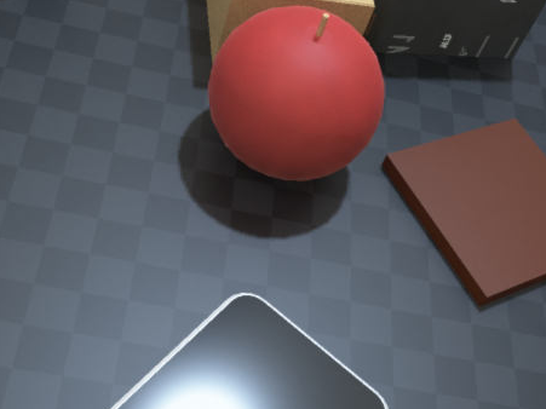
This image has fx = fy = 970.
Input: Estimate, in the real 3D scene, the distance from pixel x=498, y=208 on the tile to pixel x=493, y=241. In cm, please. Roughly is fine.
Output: 2 cm
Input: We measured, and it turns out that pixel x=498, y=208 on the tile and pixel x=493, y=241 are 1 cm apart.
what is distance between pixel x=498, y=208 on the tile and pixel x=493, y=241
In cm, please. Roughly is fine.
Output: 1 cm
